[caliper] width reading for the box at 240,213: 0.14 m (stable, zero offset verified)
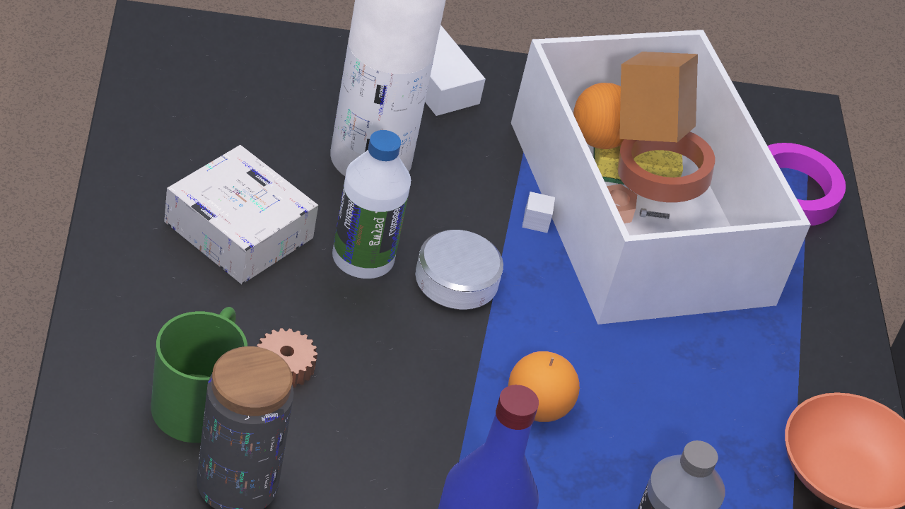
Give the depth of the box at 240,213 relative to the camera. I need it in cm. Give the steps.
Physical size = 14.0 cm (your figure)
Edges: (192, 173), (289, 252)
Apparent size = sqrt((289 - 192)**2 + (252 - 173)**2) = 125 px
Focal length ~ 1910 px
Distance = focal length * physical size / apparent size = 1910 * 14.0 / 125 = 213.9 cm
